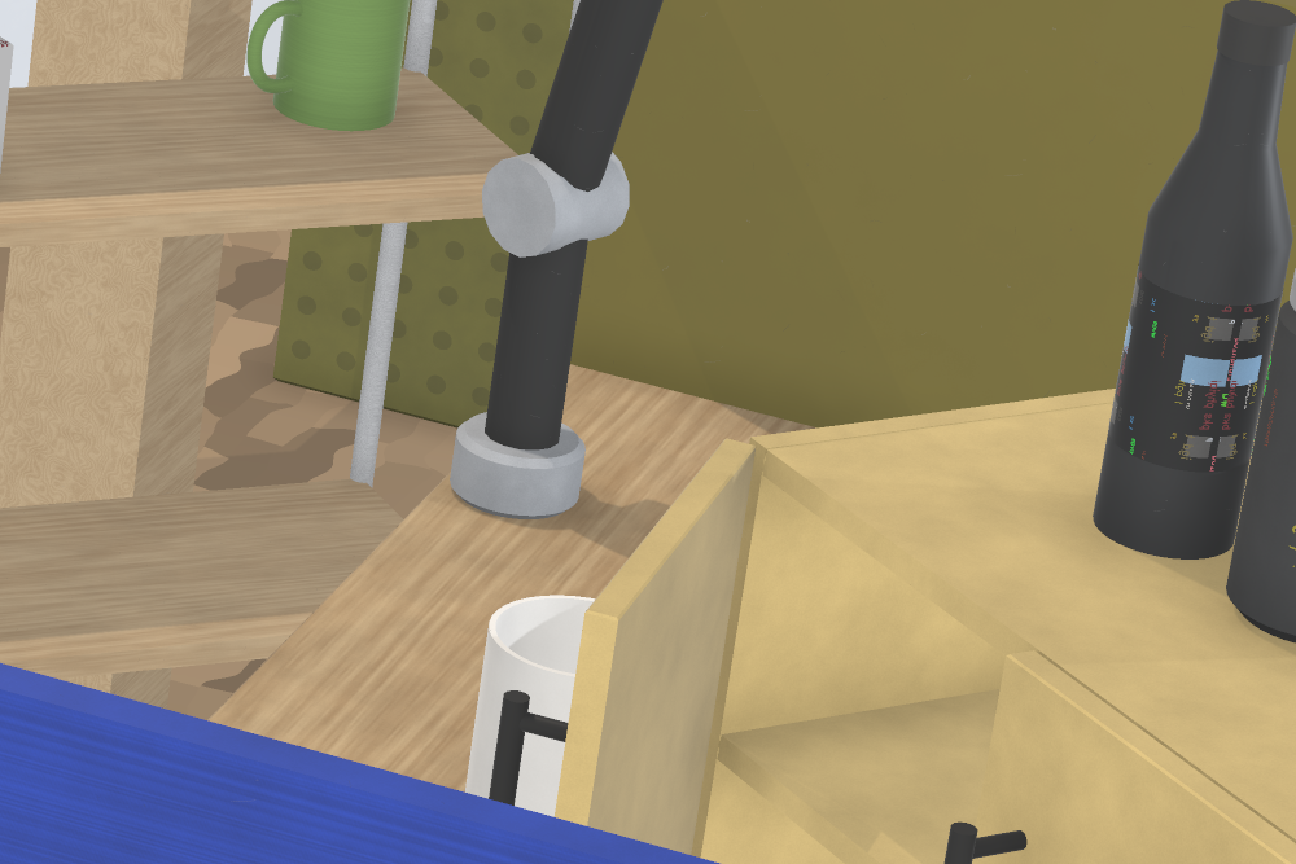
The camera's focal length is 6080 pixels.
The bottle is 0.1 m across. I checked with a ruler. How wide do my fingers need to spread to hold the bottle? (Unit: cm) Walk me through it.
True size = 10.0 cm (given)
Answer: 10.0 cm
